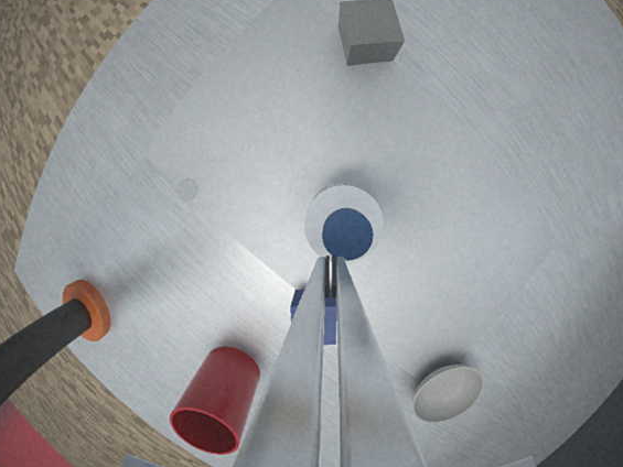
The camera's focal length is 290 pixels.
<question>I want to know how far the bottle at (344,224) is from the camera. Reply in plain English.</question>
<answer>The distance from the camera to the bottle at (344,224) is 163 millimeters.</answer>
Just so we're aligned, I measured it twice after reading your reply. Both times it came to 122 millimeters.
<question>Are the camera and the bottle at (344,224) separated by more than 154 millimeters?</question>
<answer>No</answer>
